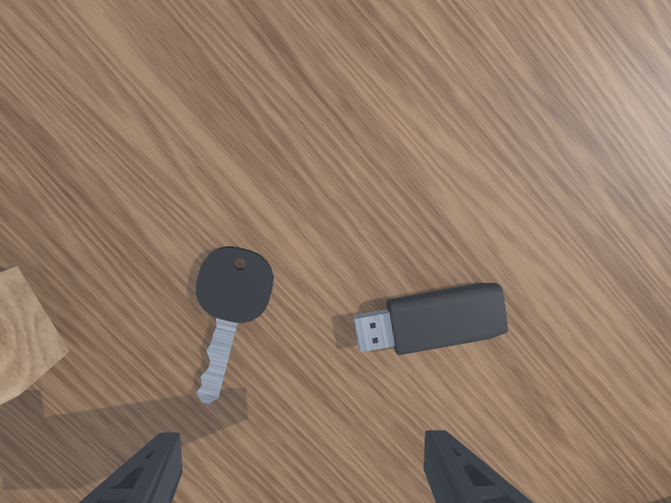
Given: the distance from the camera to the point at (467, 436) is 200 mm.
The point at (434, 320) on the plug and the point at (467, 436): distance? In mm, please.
52 mm
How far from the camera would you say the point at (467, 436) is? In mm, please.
200 mm
